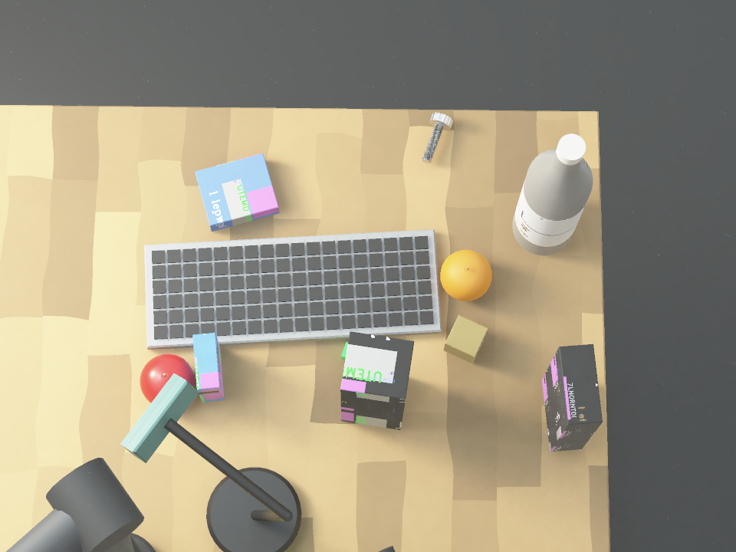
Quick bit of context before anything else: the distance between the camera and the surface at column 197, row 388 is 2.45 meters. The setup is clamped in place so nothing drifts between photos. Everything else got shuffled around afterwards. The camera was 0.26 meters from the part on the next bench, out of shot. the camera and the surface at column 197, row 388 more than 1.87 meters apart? Yes
